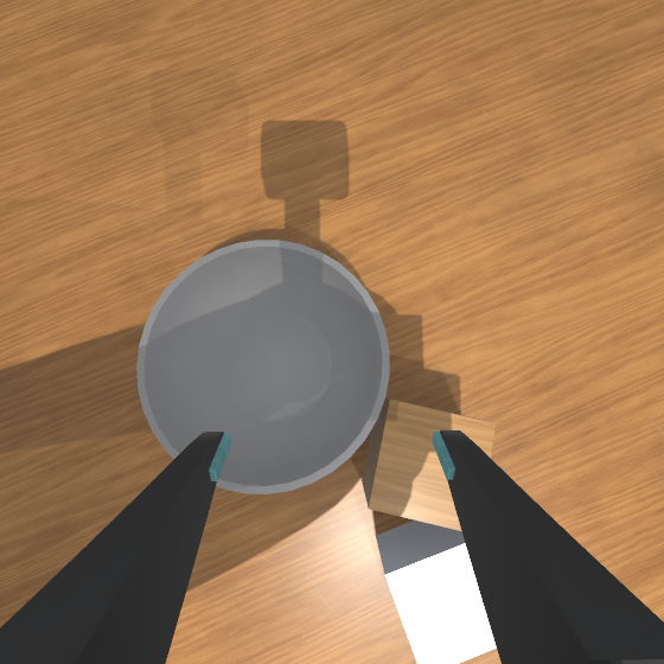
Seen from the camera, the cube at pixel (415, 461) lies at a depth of 142 mm.
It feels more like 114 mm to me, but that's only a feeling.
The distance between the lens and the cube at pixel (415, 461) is 142 mm.
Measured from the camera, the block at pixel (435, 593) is 139 mm away.
